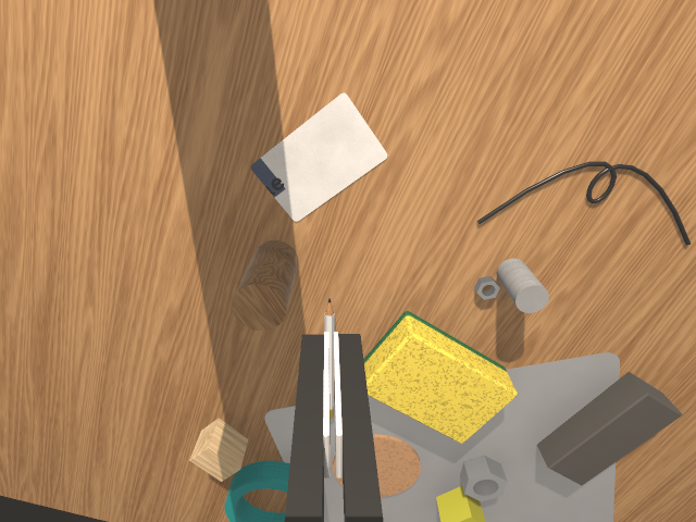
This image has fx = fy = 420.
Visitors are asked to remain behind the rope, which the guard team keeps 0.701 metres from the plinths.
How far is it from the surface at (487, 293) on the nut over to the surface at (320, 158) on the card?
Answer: 0.172 metres
